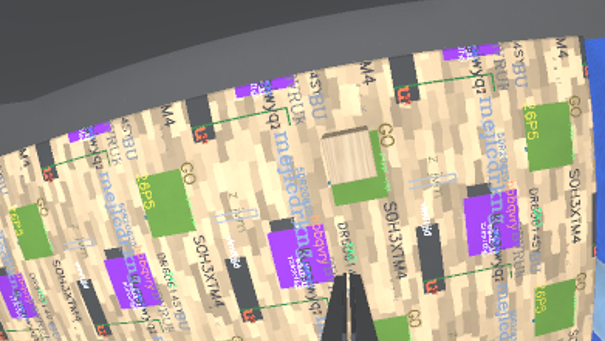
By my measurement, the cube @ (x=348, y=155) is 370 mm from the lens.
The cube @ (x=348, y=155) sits 370 mm from the camera.
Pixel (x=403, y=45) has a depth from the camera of 1025 mm.
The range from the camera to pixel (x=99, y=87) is 1119 mm.
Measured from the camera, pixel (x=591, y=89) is 762 mm away.
